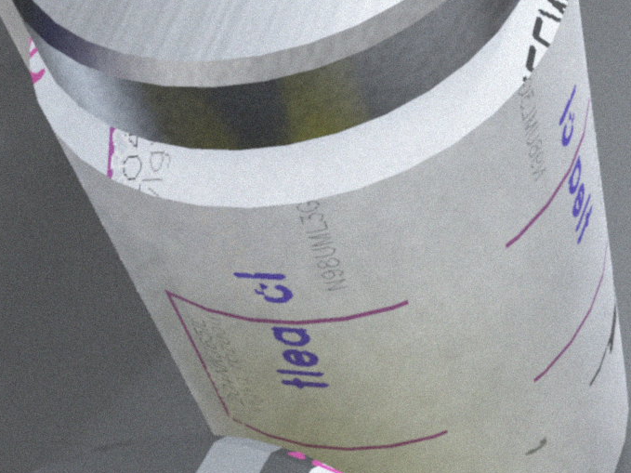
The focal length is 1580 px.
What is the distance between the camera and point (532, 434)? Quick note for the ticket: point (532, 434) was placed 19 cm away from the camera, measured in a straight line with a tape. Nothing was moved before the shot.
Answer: 19 cm
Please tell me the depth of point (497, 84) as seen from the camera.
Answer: 14.8 cm
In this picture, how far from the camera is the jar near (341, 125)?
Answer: 14.2 cm
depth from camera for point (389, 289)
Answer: 15.8 cm
